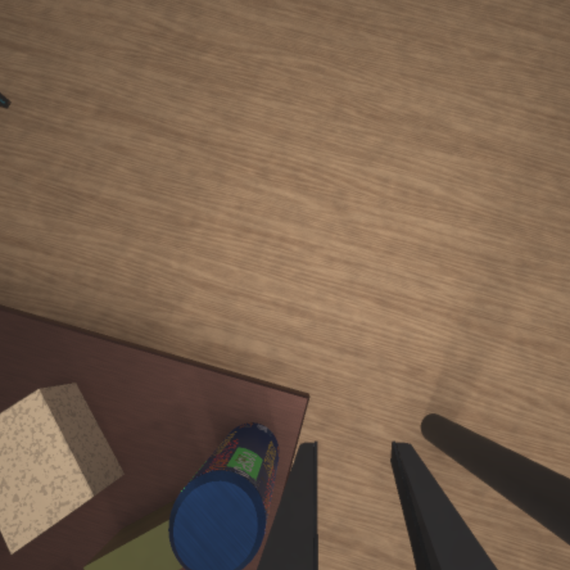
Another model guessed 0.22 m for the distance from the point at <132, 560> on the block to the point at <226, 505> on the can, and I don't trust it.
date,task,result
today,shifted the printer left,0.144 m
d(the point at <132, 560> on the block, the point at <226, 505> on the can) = 0.133 m
